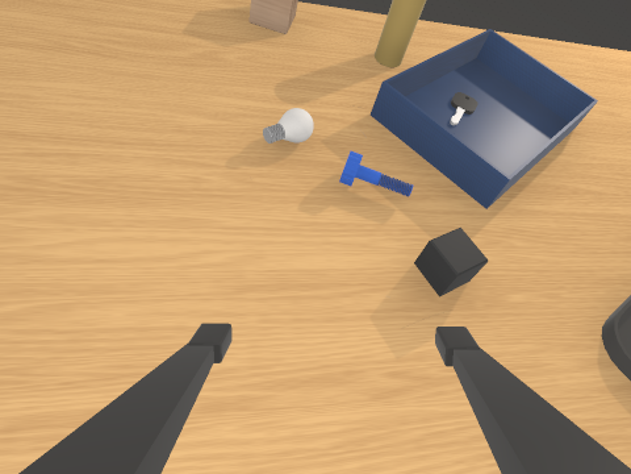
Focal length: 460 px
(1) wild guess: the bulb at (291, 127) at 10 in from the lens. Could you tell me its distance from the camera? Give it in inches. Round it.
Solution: About 13 in
